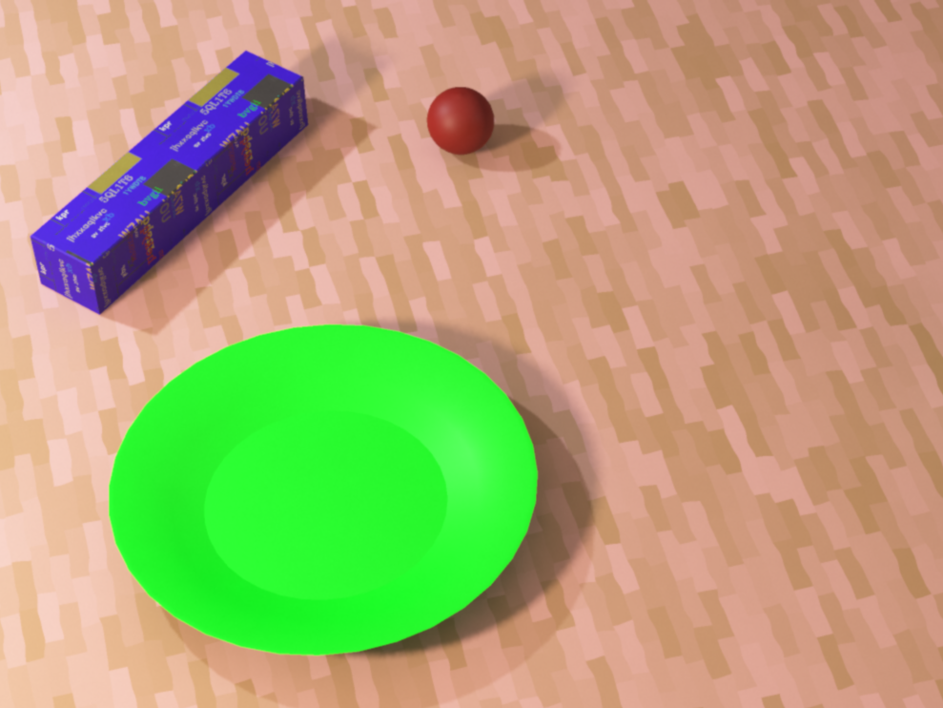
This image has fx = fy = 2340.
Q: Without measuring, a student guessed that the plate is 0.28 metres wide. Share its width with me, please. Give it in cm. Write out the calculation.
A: Distance ≈ 127.7 cm
Endpoints: (109, 489), (536, 489)
Size in the image = 536 - 109 = 427 px
Physical size = distance · size in the image / focal length = 127.7 · 427 / 2340 = 23.3 cm
